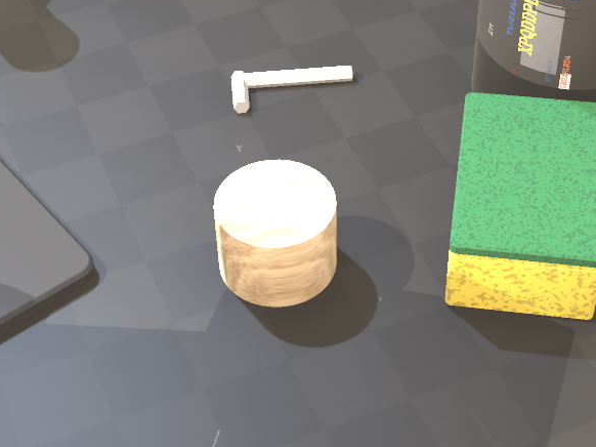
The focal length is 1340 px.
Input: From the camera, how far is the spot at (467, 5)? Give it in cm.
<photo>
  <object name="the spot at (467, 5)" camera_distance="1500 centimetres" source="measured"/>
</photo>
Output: About 72.7 centimetres, going by the photo. Is 1500 centimetres a typo?
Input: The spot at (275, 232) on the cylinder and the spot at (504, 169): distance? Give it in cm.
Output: 10.5 centimetres
